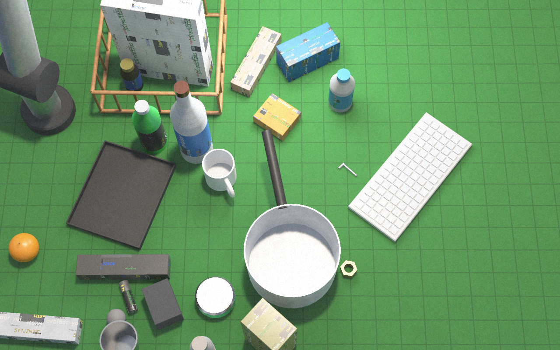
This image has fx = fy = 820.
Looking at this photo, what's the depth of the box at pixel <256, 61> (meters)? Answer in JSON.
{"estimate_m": 1.94}

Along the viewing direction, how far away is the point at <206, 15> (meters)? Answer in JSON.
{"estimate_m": 2.02}

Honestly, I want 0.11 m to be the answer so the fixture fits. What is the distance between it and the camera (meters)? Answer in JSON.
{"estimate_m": 2.02}

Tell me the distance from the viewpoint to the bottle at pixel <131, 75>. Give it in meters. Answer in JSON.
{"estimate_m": 1.88}

